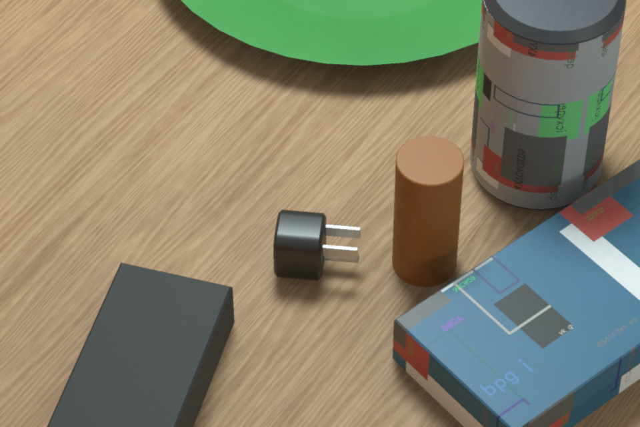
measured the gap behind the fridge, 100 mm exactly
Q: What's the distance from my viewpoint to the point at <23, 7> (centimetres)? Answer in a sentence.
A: The point at <23, 7> has a depth from the camera of 110.6 cm.
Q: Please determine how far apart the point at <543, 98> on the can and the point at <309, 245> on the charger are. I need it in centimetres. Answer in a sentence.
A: The 3D distance between the point at <543, 98> on the can and the point at <309, 245> on the charger comes to 12.9 cm.
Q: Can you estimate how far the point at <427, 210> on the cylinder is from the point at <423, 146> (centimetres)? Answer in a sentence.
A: The straight-line distance between the point at <427, 210> on the cylinder and the point at <423, 146> is 3 cm.
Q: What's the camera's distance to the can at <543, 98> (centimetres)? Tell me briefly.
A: The depth of the can at <543, 98> is 94.5 cm.
